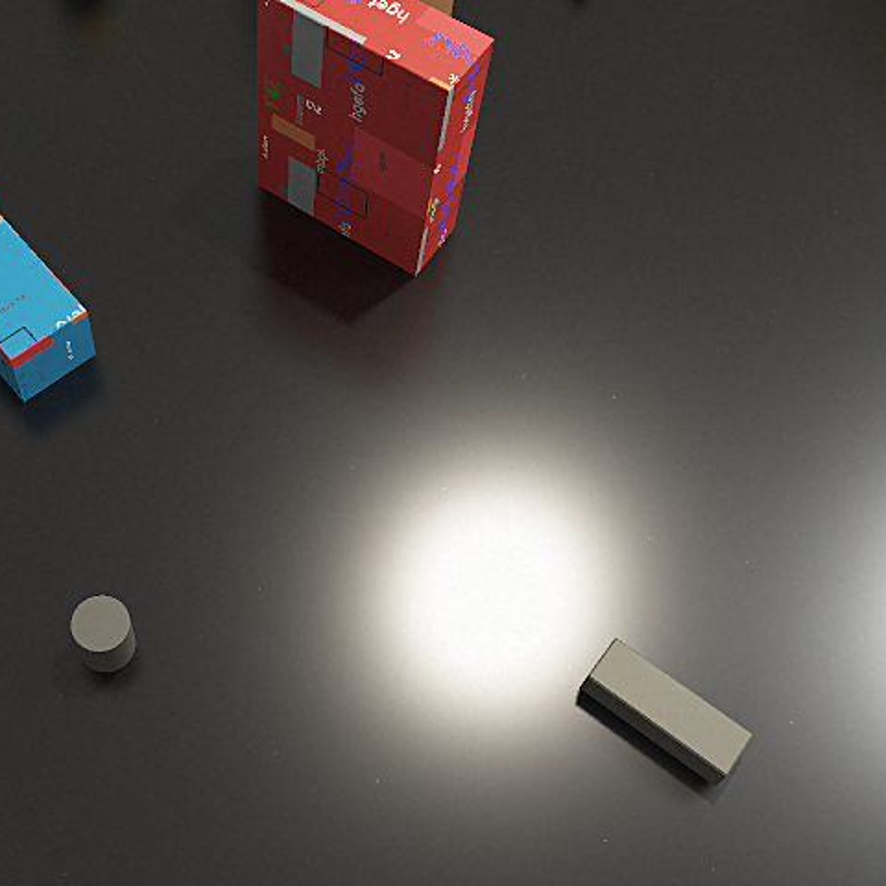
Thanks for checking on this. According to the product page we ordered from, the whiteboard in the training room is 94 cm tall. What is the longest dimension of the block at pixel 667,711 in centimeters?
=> Approximately 10.7 cm.
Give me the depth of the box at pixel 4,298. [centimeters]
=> Approximately 101 cm.
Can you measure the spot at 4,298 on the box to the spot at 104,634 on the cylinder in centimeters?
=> Approximately 27.3 cm.
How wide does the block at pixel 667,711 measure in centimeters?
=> Approximately 4.1 cm.
